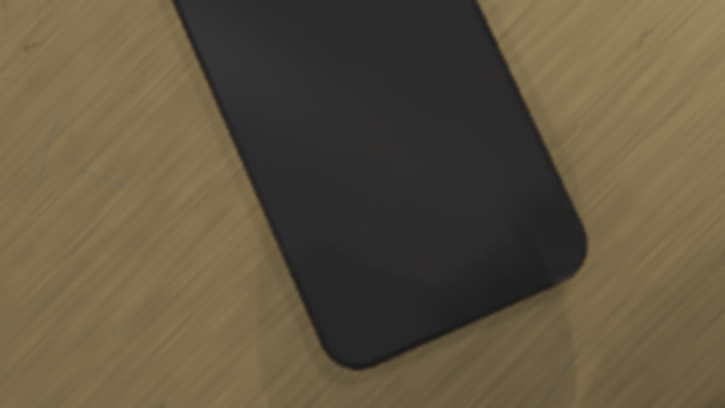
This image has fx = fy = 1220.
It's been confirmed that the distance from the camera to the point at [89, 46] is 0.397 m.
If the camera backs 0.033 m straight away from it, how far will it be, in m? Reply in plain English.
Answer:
It works out to 0.43 m.
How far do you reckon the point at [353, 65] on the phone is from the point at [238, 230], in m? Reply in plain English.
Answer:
I get 0.064 m.
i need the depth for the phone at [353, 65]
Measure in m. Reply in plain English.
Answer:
0.374 m.
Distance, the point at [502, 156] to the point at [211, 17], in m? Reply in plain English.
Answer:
0.101 m
